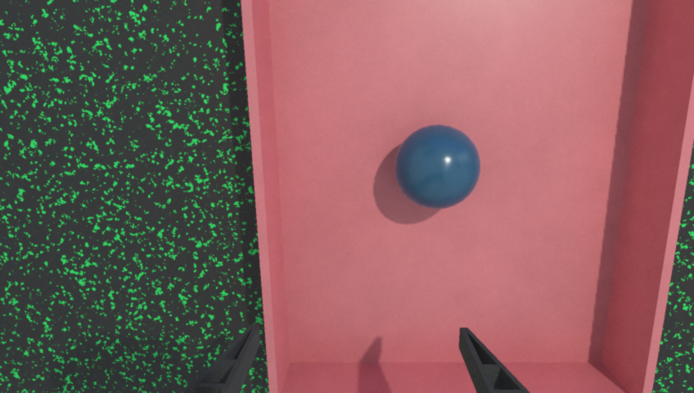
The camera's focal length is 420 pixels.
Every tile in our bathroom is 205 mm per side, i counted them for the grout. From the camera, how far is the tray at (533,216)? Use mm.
212 mm
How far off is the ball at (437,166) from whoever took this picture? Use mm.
170 mm
